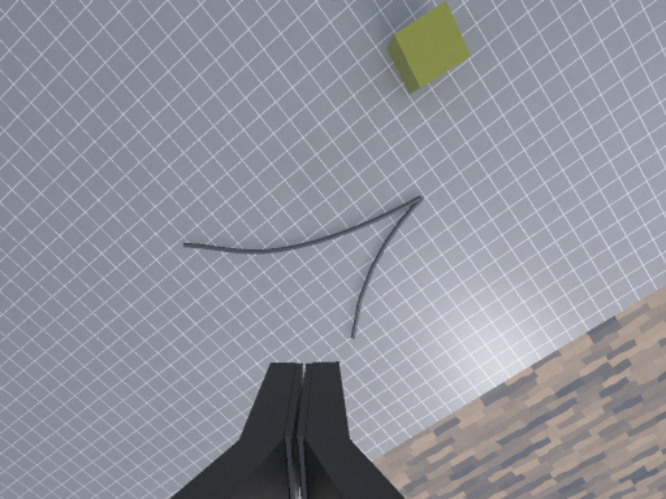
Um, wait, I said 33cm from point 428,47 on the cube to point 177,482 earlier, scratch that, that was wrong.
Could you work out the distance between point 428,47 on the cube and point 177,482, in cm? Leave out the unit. 43
